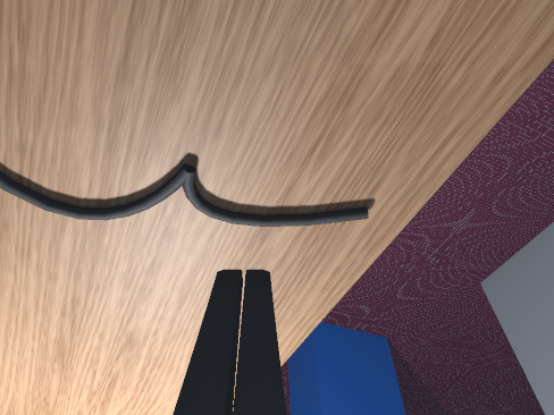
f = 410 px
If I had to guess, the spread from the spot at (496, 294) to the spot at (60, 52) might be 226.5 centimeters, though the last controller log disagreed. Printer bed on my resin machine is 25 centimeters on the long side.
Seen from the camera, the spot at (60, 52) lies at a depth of 17.2 centimeters.
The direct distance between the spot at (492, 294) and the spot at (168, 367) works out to 148.4 centimeters.
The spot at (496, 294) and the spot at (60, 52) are 163.9 centimeters apart.
